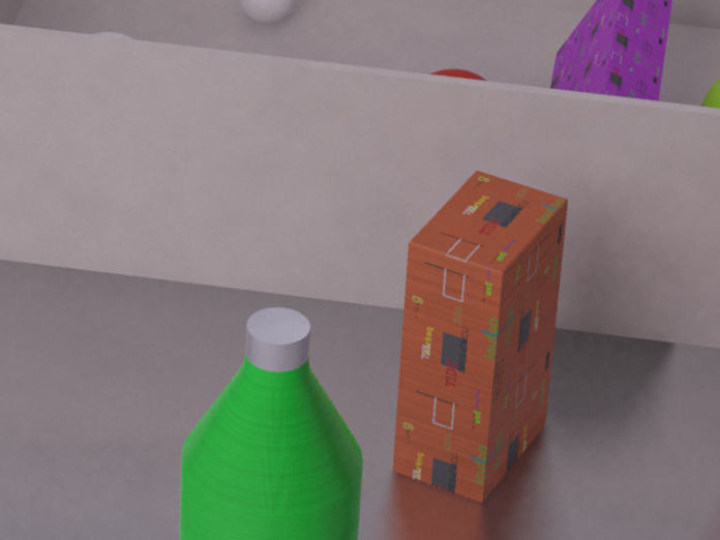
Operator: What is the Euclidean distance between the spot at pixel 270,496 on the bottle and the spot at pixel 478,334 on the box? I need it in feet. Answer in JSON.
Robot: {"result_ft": 1.2}
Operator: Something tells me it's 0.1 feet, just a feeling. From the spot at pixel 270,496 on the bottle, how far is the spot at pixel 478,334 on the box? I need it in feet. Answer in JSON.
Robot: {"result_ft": 1.2}
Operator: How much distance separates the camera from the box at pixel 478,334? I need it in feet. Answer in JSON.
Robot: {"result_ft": 6.5}
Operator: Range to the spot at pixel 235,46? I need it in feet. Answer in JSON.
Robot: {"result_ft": 8}
